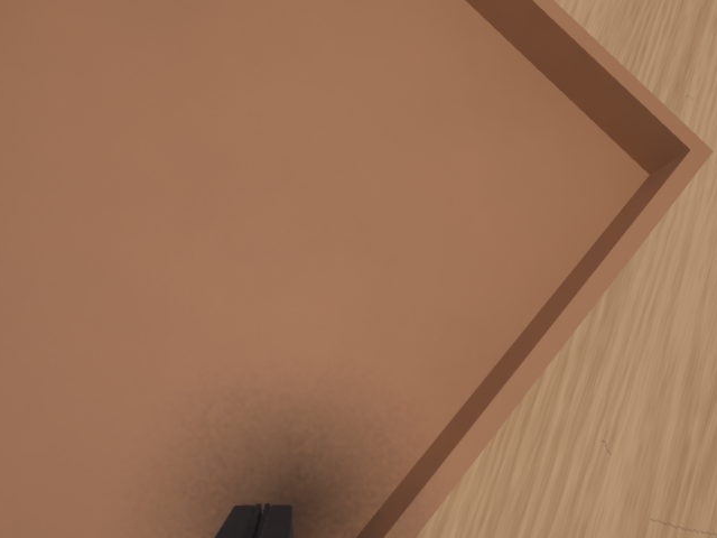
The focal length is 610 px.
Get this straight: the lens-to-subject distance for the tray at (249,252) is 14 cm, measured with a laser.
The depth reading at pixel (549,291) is 15.2 cm.
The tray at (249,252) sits 14 cm from the camera.
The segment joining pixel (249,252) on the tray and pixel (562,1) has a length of 12 cm.
